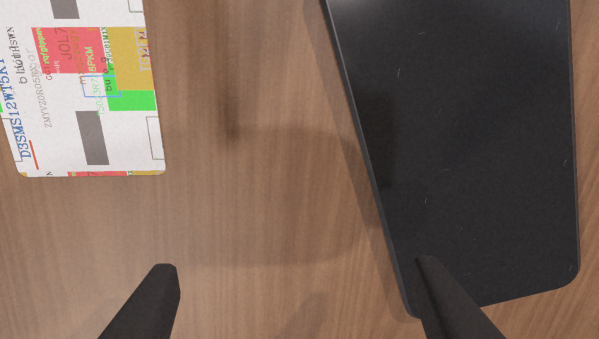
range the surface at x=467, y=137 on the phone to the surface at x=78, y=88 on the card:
13.5 cm
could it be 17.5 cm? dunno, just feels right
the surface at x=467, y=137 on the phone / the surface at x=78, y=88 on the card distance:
13.5 cm
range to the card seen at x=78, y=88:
17 cm
